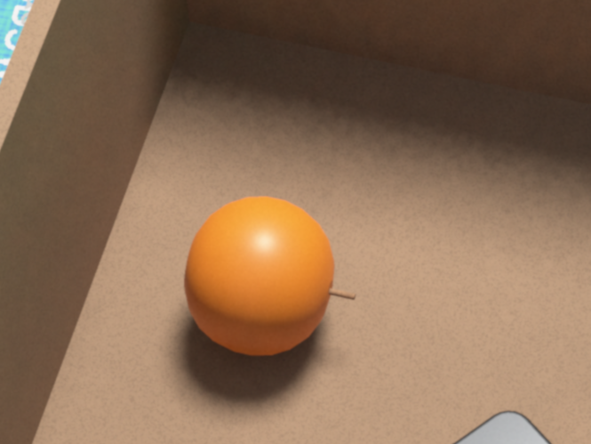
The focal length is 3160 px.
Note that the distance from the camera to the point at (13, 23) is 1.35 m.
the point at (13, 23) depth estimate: 1.35 m
